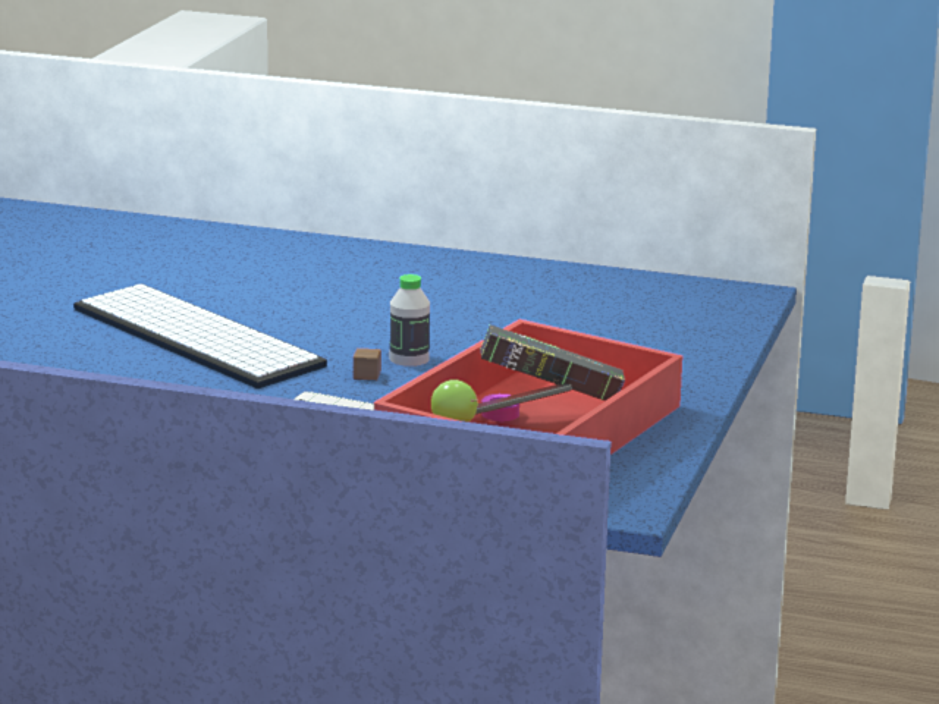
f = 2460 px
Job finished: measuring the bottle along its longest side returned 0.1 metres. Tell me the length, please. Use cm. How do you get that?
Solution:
Real size = 10.0 cm, as given
No estimate is needed, so the answer is 10.0 cm.
